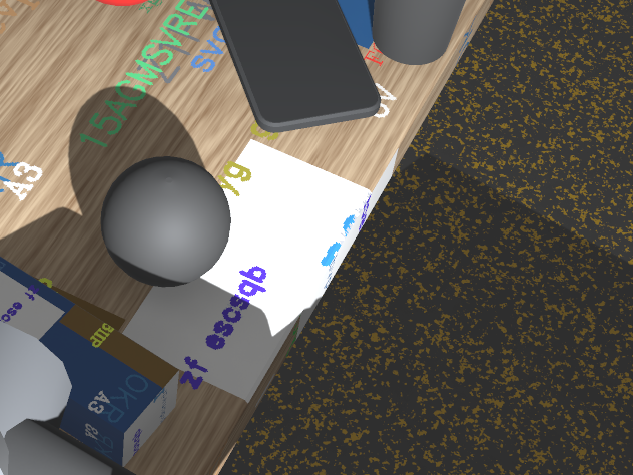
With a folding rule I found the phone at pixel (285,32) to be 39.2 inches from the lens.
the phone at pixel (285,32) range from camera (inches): 39.2
